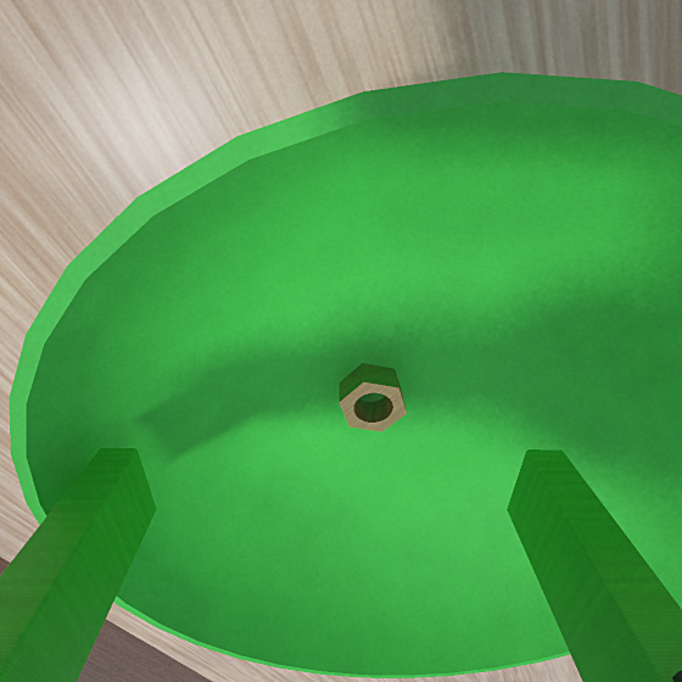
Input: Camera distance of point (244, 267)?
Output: about 0.093 metres
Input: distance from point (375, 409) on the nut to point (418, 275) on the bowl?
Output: about 0.049 metres
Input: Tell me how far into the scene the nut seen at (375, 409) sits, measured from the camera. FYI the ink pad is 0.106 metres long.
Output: about 0.133 metres
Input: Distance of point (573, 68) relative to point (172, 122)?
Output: about 0.094 metres
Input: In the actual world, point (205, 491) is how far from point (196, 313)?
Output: about 0.072 metres
